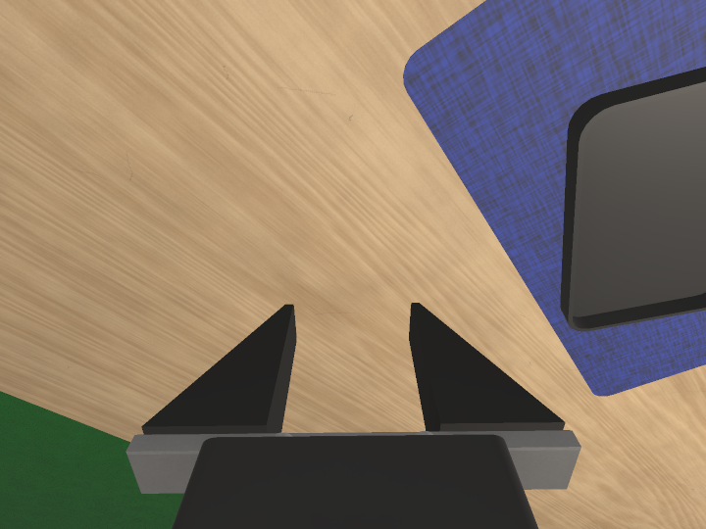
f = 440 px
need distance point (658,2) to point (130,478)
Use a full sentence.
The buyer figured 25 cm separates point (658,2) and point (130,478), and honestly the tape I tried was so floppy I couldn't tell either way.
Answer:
As the crow flies, point (658,2) to point (130,478) is 233.1 cm.
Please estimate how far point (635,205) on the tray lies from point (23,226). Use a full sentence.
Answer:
The direct distance between point (635,205) on the tray and point (23,226) works out to 34 cm.
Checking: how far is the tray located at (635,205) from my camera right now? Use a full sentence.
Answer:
Measured from the camera, the tray located at (635,205) is 23.7 cm away.
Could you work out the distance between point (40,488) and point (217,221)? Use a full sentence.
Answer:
The vector from point (40,488) to point (217,221) has a length of 243.8 cm.
